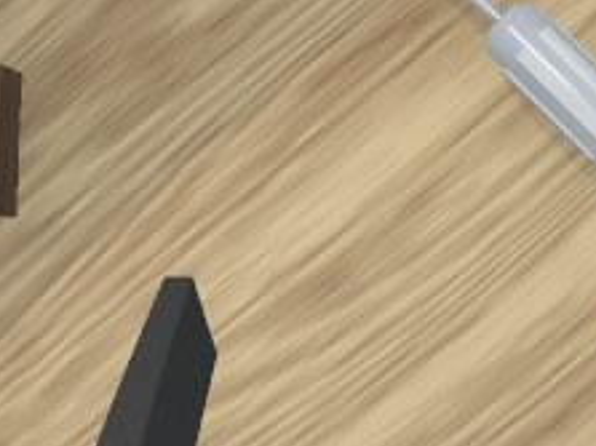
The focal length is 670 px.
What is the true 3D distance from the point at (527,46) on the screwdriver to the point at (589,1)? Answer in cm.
3.6
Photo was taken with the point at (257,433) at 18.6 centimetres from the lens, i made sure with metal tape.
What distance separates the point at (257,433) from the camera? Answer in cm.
18.6
